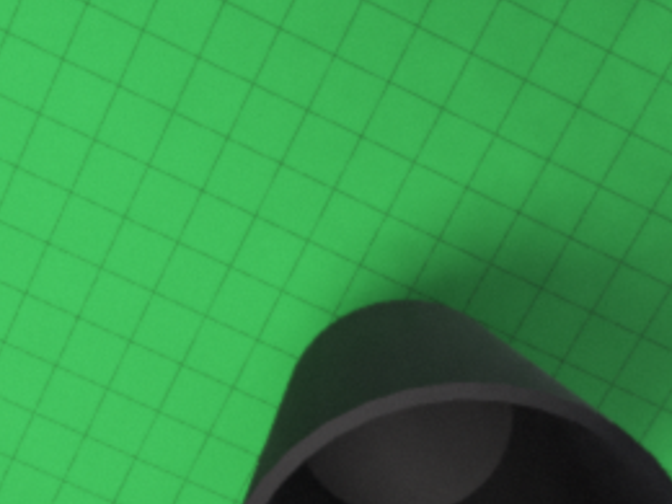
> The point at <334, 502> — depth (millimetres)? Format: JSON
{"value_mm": 269}
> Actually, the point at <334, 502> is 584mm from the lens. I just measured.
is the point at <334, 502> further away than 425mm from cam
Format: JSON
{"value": true}
